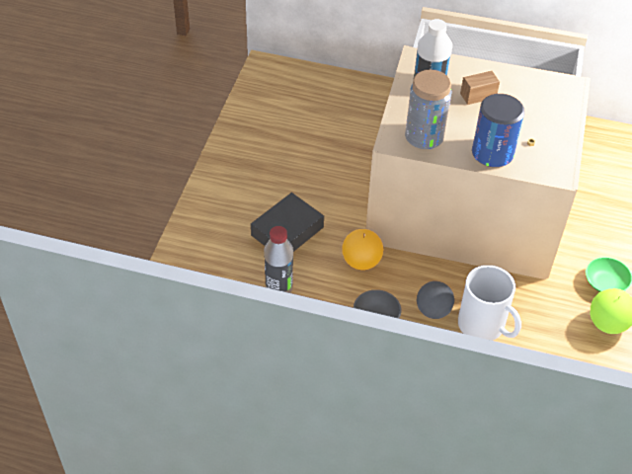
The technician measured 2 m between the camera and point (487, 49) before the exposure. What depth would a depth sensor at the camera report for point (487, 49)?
2 m
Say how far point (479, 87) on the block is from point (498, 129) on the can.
Around 0.17 m
